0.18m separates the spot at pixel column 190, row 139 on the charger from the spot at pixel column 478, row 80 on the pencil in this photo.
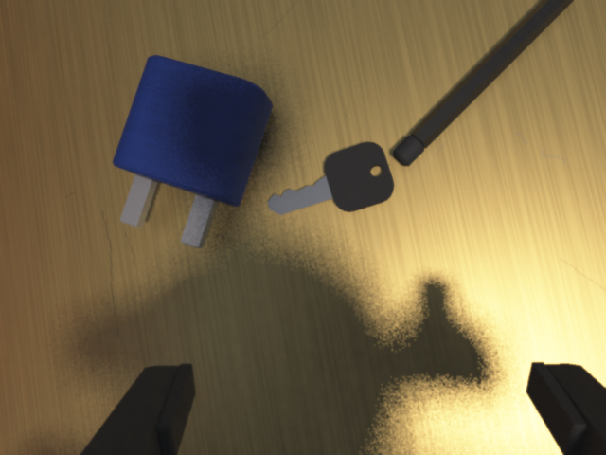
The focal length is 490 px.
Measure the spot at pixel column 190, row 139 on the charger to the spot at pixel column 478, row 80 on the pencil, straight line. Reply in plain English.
You said it's 0.18m.
